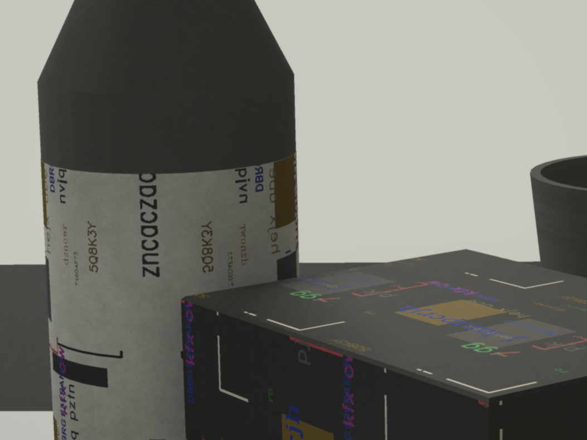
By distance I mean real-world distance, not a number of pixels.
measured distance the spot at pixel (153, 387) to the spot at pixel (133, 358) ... 0.9 cm
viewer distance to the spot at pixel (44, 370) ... 406.1 cm
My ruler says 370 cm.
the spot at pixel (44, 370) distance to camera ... 370 cm
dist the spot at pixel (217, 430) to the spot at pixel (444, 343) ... 6.4 cm
